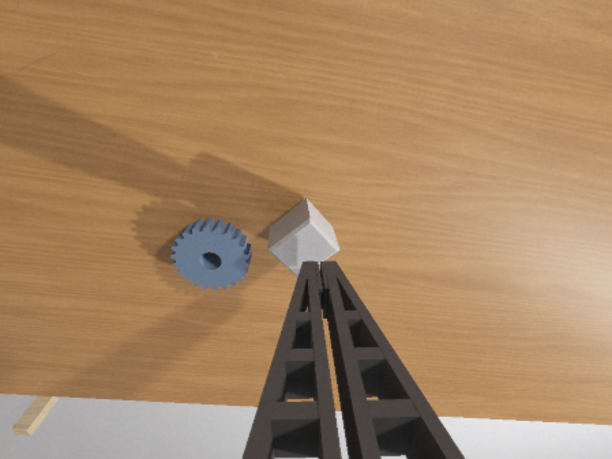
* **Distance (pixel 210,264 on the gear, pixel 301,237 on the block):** 0.057 m
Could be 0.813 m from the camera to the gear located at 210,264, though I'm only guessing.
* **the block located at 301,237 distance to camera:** 0.109 m
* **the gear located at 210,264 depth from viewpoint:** 0.133 m
